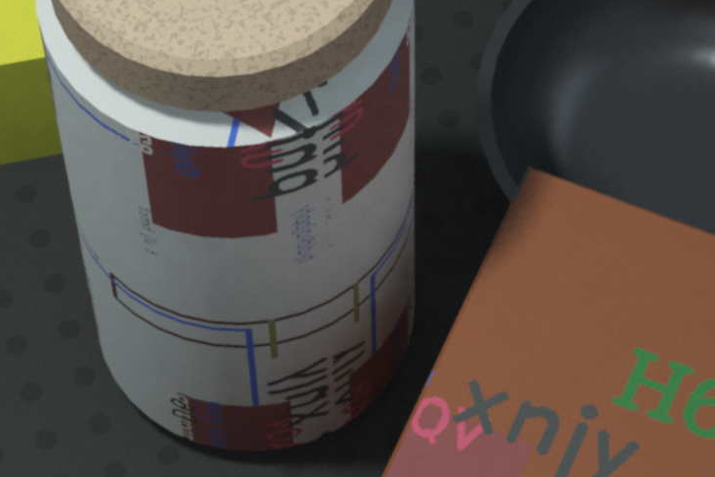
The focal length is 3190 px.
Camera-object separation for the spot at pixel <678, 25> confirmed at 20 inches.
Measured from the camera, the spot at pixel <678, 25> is 20 inches away.
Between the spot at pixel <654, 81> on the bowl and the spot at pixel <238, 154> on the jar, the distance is 4.9 inches.
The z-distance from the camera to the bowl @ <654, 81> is 20 inches.
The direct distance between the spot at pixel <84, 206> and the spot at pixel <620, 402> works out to 3 inches.
